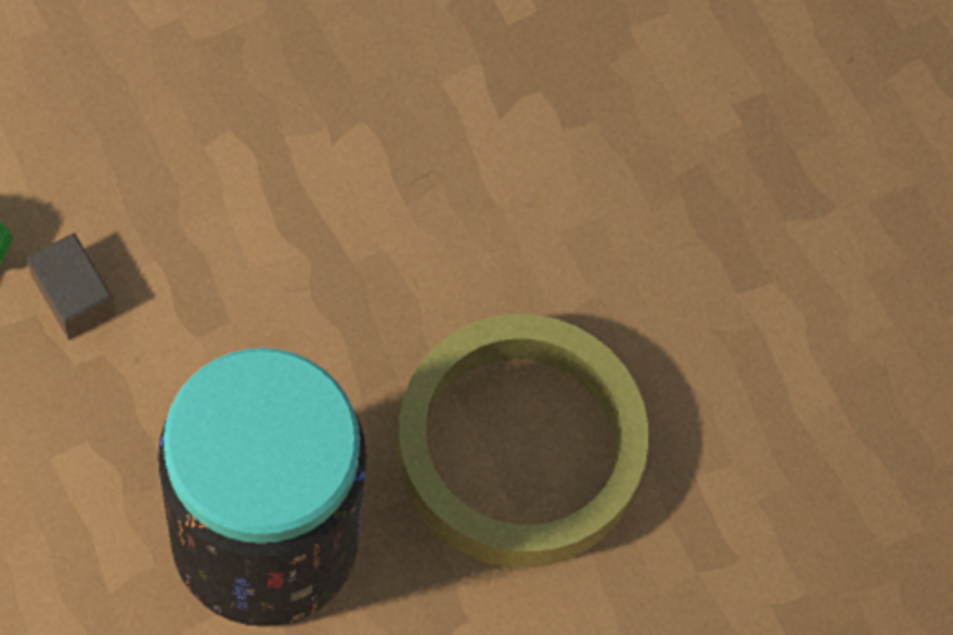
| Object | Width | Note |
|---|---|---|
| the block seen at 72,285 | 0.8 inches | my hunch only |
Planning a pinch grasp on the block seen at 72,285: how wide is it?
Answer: 0.9 inches
